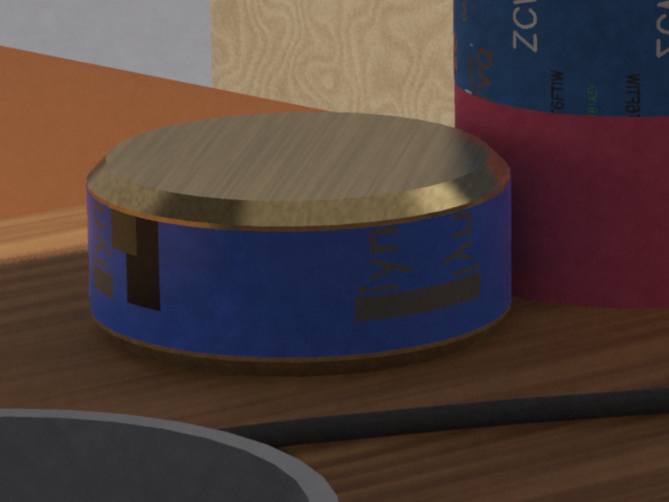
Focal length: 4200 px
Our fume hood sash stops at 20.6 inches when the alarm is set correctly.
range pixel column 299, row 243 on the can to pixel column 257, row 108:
9.6 inches.
